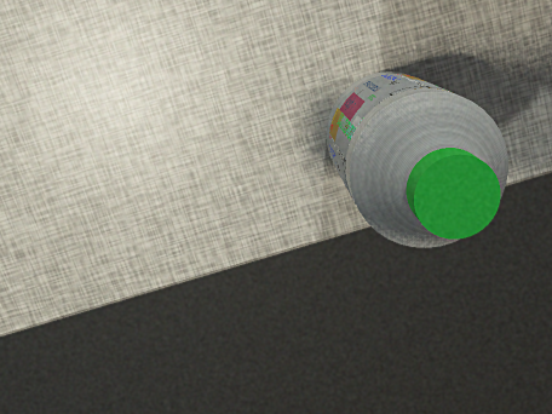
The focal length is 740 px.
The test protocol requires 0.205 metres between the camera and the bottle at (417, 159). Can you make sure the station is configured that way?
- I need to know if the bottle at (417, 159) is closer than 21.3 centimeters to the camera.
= no
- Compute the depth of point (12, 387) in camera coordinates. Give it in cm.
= 108.8
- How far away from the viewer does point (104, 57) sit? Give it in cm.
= 36.9
